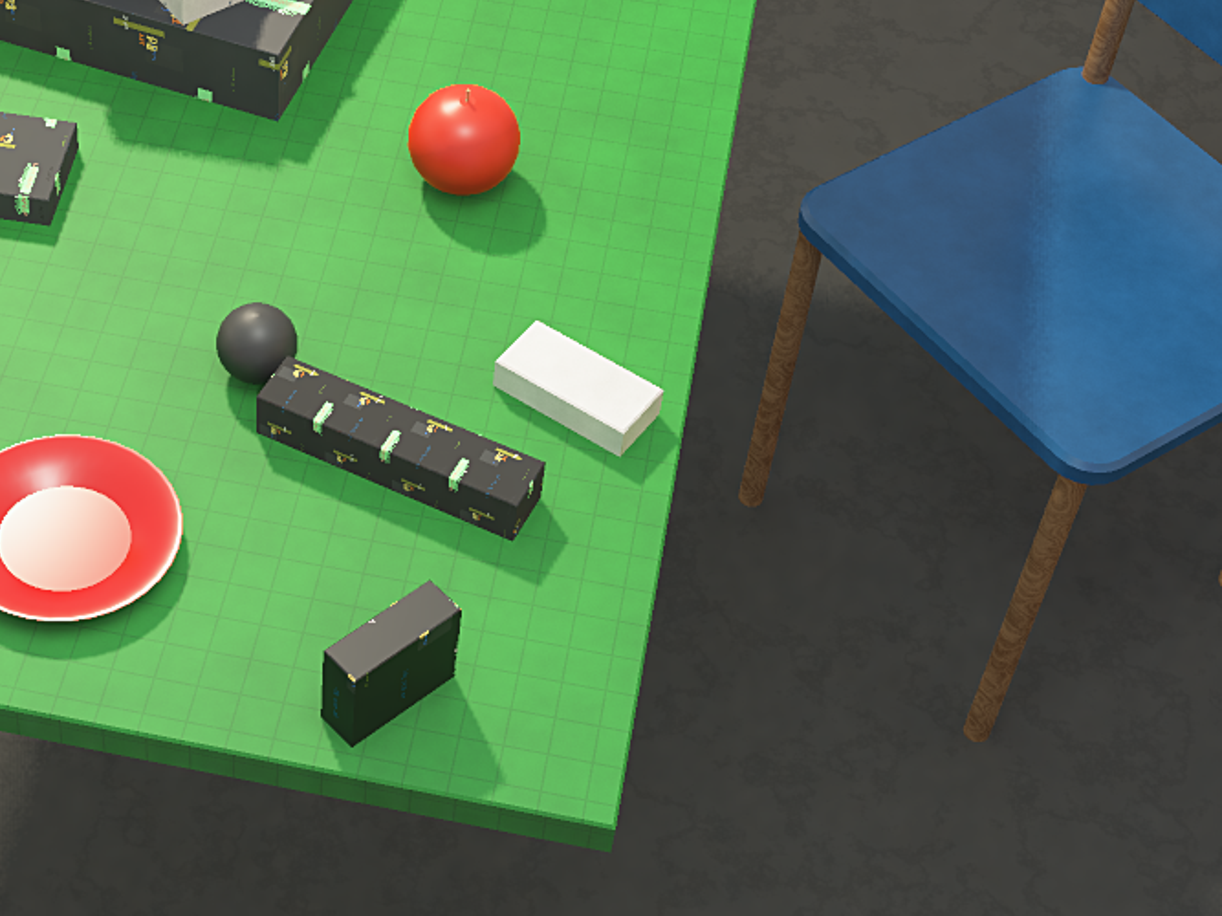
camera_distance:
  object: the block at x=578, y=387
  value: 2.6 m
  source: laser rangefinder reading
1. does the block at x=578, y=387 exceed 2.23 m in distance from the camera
Yes
